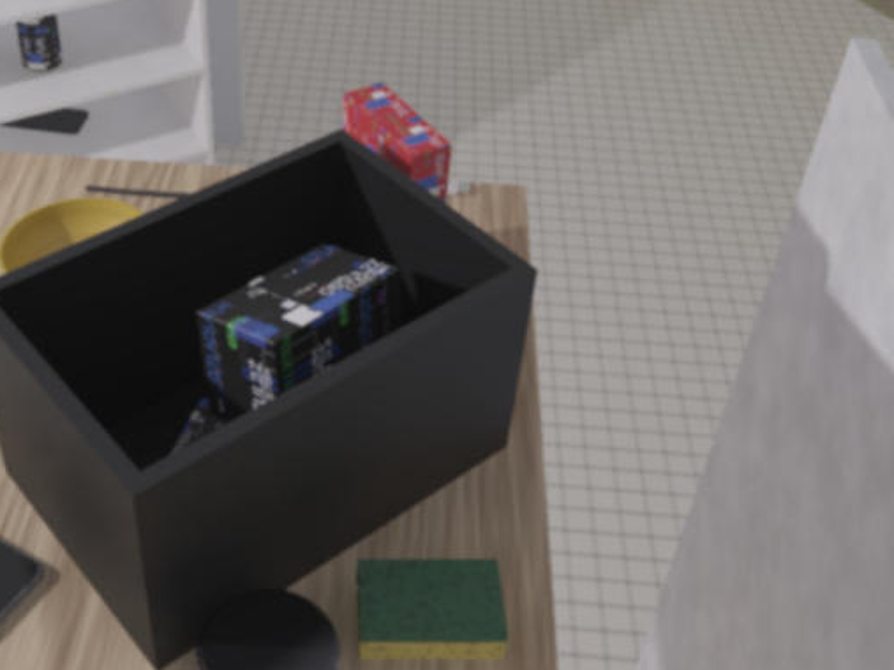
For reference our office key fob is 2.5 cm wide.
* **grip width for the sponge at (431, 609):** 6 cm
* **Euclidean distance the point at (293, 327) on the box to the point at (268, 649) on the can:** 19 cm
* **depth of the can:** 71 cm
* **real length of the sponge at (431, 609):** 9 cm
